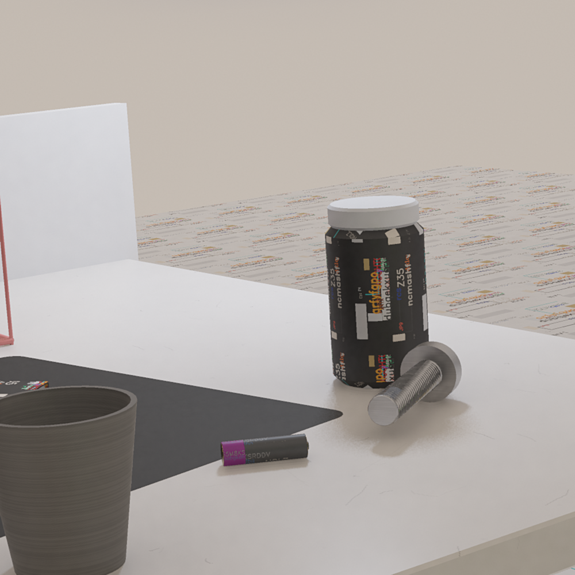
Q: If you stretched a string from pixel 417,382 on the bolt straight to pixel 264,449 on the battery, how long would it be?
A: roughly 125 millimetres
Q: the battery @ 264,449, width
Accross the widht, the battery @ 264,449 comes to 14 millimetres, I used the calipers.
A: 14 millimetres wide.
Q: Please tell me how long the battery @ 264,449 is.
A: 50 millimetres end to end.
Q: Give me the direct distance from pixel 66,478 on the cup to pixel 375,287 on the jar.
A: 372 millimetres
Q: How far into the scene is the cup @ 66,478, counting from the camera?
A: 780 millimetres from the camera.
